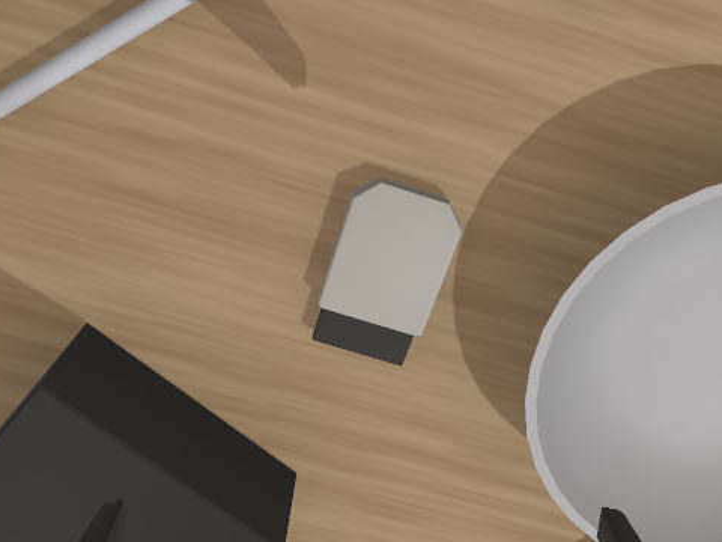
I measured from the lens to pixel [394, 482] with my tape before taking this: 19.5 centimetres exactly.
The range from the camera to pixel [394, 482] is 19.5 centimetres.
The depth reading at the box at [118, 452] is 16 centimetres.
